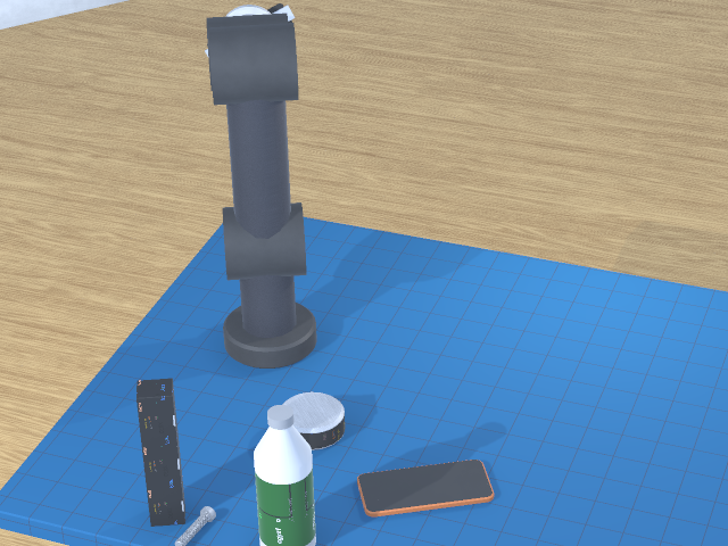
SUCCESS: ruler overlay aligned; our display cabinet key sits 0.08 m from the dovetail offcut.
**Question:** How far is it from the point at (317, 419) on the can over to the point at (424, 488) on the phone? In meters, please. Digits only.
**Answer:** 0.17

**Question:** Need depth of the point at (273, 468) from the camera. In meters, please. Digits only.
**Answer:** 2.04

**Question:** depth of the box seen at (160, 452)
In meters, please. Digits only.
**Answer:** 2.11

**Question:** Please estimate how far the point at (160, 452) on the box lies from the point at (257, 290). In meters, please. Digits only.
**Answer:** 0.36

